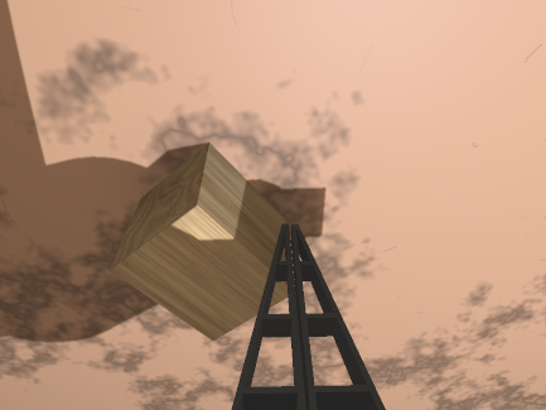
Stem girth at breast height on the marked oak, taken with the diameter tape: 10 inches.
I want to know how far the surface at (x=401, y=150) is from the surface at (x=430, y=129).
Somewhere around 0.6 inches.
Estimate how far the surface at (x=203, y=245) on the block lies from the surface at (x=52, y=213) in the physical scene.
About 4 inches.
